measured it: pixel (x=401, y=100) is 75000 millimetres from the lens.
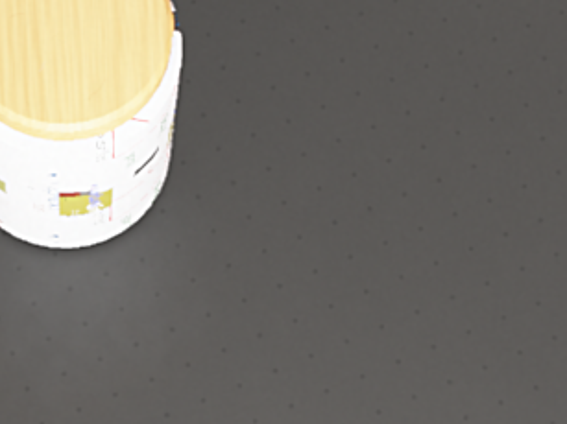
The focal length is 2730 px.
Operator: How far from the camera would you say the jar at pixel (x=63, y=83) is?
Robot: 873 millimetres.
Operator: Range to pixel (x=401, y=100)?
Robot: I think there's been a mix-up: it looks like 1027 millimetres, not 75000 millimetres.
